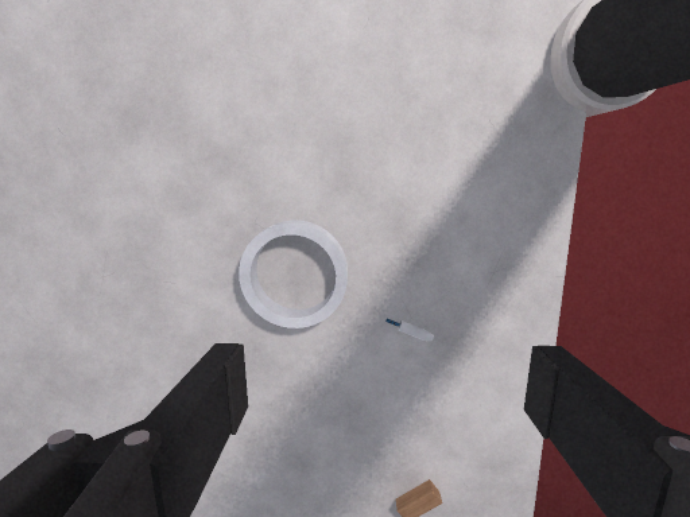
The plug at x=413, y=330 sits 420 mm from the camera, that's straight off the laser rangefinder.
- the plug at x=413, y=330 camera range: 420 mm
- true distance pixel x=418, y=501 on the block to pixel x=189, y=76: 522 mm
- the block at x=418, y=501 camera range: 453 mm
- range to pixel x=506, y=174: 396 mm
